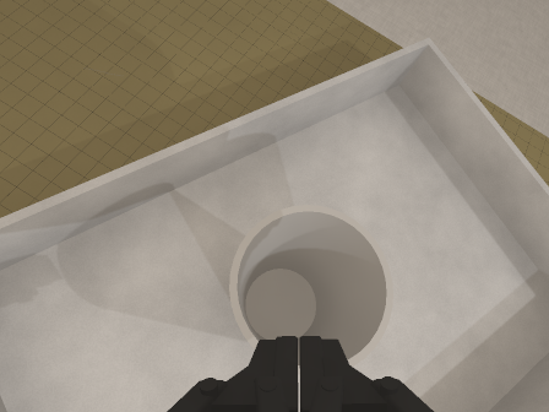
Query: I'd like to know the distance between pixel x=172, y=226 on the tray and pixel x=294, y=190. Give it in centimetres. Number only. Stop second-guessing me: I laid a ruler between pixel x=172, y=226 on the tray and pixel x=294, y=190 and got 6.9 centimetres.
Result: 6.9
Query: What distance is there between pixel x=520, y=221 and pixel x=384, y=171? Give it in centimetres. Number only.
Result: 8.5
